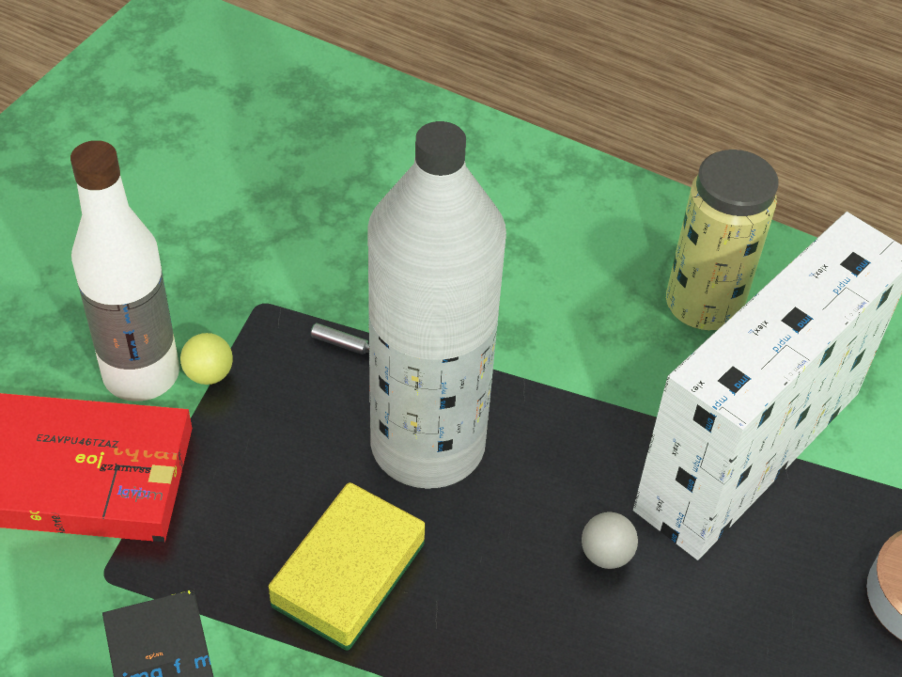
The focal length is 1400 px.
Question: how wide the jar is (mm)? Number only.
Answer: 64

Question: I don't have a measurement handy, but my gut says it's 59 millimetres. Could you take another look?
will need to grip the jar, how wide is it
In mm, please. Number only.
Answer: 64

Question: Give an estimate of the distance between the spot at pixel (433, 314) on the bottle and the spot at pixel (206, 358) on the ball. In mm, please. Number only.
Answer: 253

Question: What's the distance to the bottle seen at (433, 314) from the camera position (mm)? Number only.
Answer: 888

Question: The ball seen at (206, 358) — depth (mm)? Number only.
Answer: 1068

